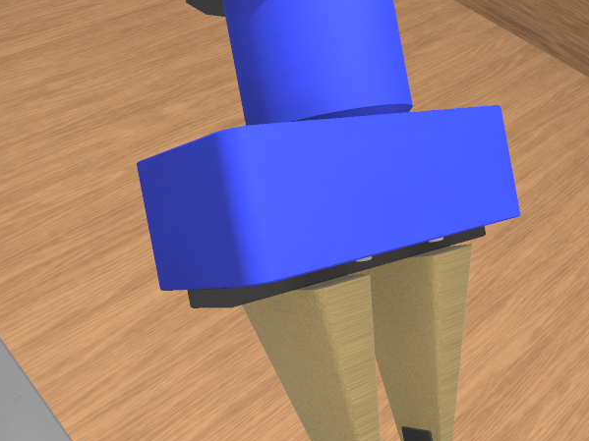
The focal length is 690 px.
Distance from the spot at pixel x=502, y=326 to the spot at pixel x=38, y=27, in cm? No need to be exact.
Around 136 cm, point to point.
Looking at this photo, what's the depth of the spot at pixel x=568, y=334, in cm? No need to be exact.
Looks like 152 cm.
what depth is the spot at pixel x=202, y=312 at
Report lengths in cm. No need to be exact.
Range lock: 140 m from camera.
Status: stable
About 136 cm, going by the photo. Is 140 m a typo?
